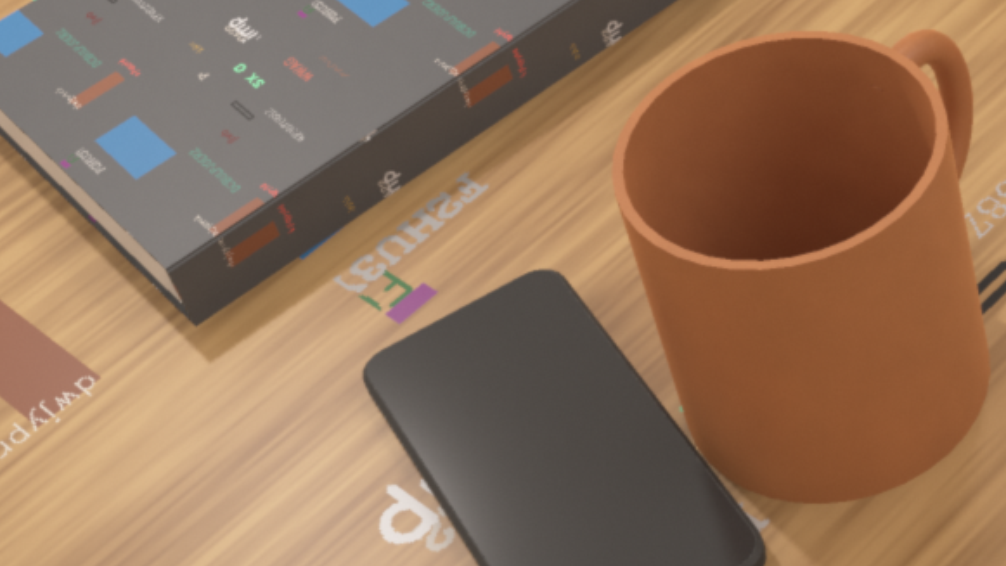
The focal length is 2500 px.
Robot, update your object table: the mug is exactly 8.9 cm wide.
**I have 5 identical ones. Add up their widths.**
44.5 cm

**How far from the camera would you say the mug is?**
64.7 cm

